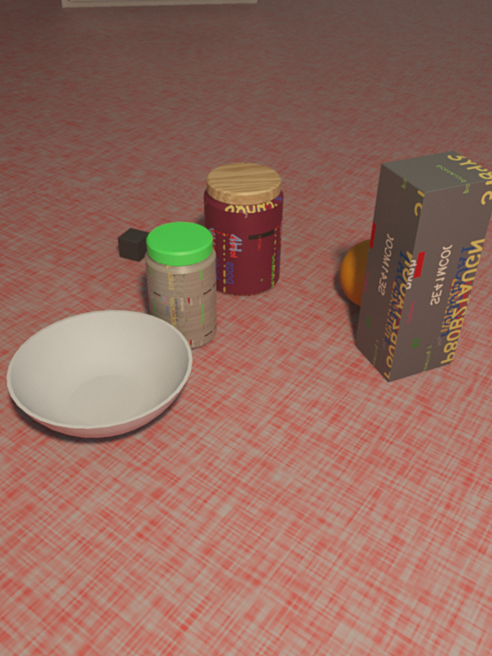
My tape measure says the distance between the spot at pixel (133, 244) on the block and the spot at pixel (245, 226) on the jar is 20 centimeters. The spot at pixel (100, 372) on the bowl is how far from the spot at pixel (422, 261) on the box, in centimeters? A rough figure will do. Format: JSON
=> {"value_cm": 37}
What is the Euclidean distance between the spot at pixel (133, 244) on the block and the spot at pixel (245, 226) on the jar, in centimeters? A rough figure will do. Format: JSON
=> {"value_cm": 20}
